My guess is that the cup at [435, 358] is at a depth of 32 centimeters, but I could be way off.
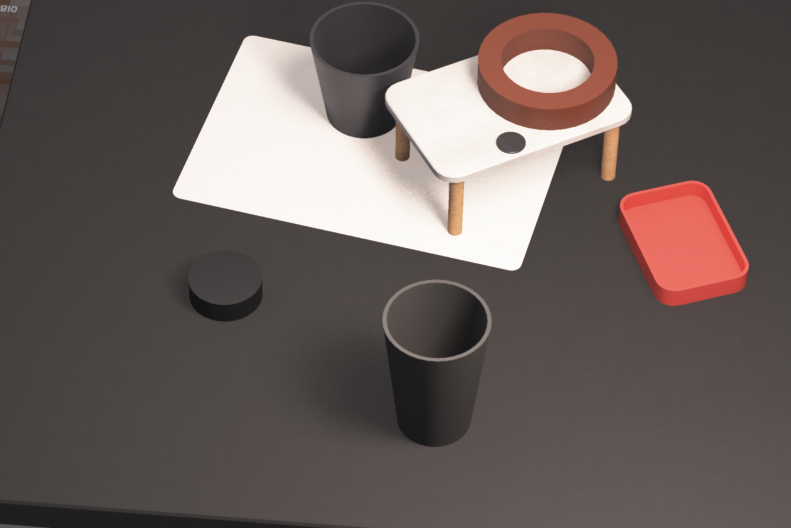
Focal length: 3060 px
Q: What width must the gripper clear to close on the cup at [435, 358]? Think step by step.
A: Distance ≈ 227.4 cm
Opposite edges: (390, 369), (484, 355)
Span in pixels = √((484 - 390)² + (369 - 355)²) = 95 px
Physical span = distance · span in pixels / focal length = 227.4 · 95 / 3060 = 7.1 cm
